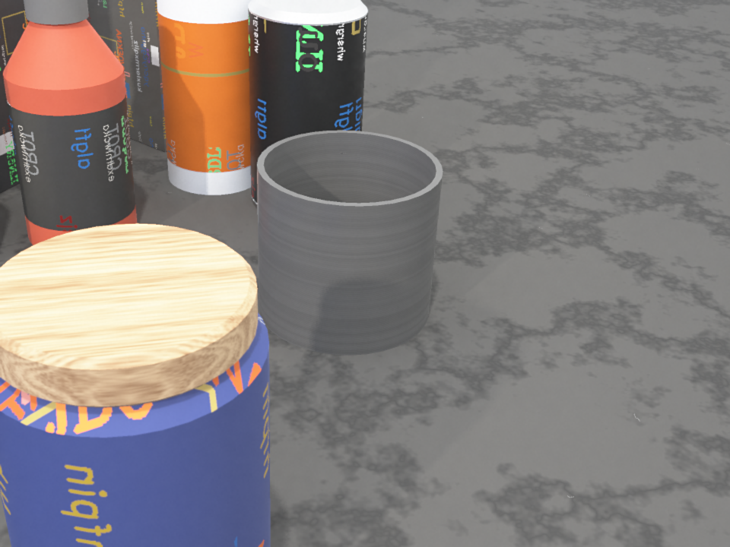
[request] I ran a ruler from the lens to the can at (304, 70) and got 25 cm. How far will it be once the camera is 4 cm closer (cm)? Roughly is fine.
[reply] 21 cm
